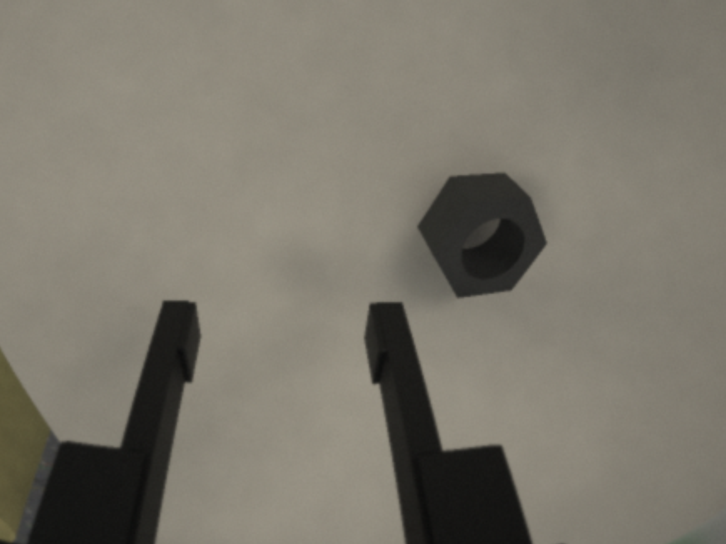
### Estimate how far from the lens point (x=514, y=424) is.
22.2 cm

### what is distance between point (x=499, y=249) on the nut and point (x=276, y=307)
7.4 cm

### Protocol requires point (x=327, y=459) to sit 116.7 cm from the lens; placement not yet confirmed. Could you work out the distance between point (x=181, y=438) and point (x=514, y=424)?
16 cm

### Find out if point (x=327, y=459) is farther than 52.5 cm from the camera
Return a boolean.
False

